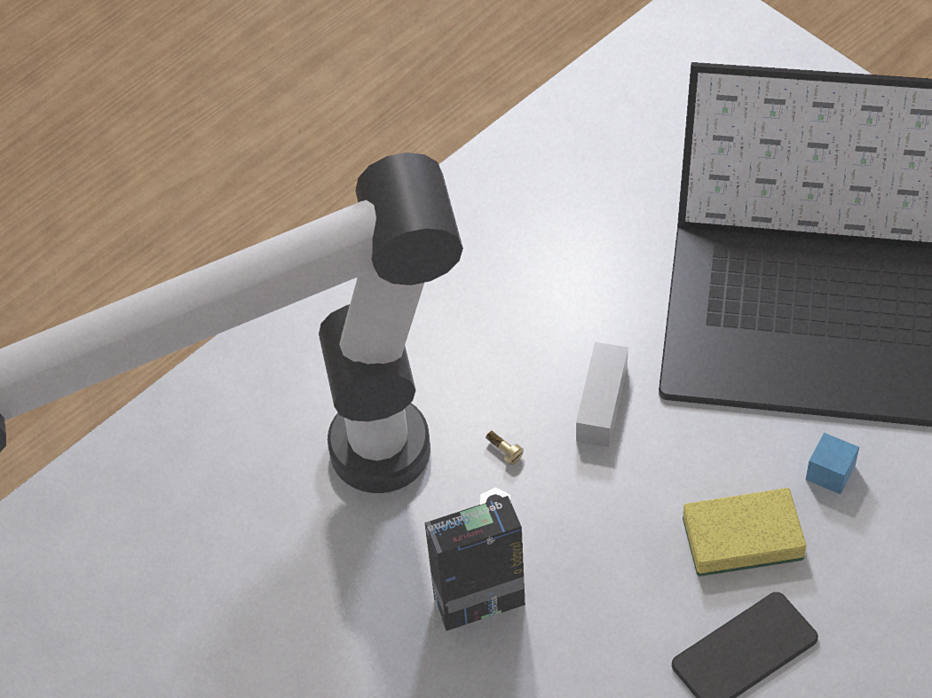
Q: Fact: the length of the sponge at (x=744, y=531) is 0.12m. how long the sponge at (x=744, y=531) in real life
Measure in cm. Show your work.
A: Real span ≈ 12.0 cm (given)
Answer: 12.0 cm
